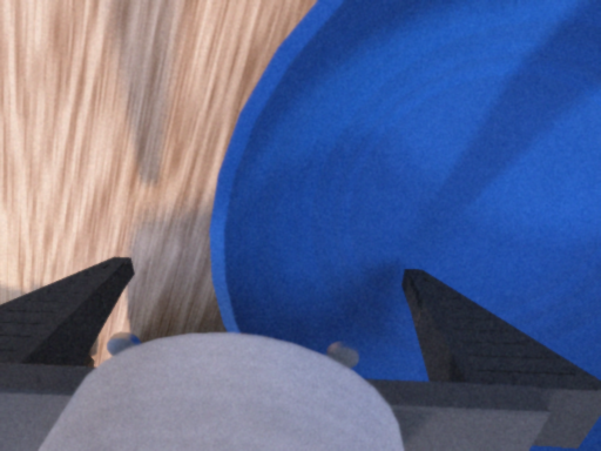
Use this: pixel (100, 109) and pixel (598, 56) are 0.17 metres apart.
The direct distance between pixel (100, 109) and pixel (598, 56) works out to 0.17 metres.
